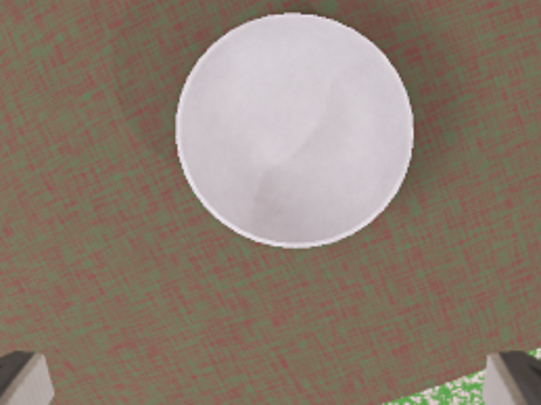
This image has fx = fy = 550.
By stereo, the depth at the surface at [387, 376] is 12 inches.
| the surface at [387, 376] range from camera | 12 inches. |
